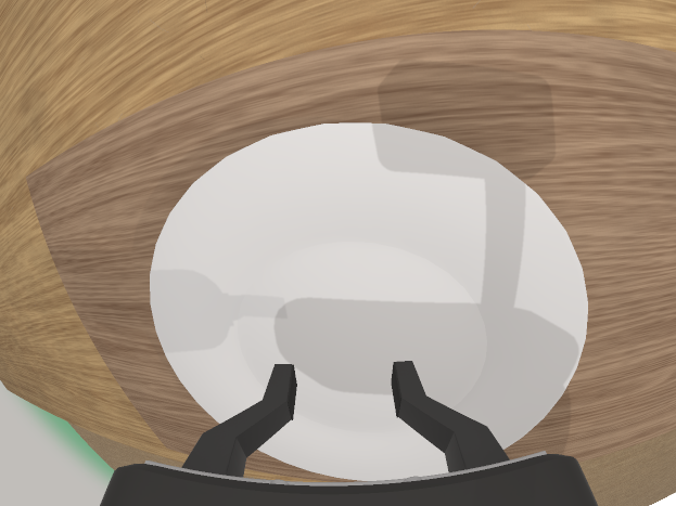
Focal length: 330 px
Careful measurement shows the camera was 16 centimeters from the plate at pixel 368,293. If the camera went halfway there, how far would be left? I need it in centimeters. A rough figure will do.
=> 8
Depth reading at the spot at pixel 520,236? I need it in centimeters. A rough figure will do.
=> 12
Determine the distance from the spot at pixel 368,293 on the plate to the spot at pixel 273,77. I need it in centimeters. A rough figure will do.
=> 11
